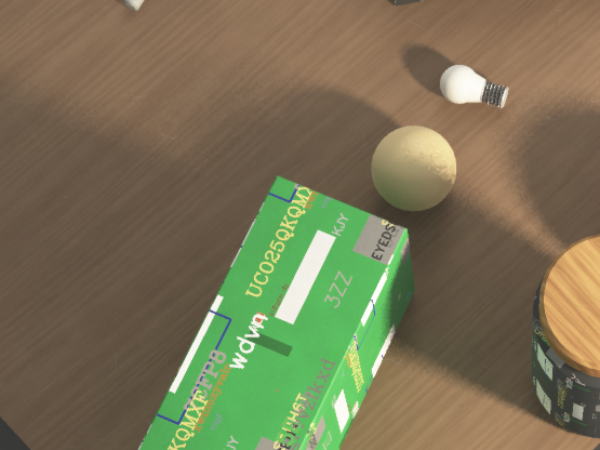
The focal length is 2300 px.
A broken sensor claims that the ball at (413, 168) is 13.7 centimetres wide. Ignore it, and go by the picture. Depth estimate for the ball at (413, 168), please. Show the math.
True size ≈ 4.1 cm
Opposite edges: (372, 168), (455, 168)
Apparent size = 455 - 372 = 83 px
Distance from the camera = focal length · true size / apparent size = 2300 · 4.1 / 83 = 113.6 cm
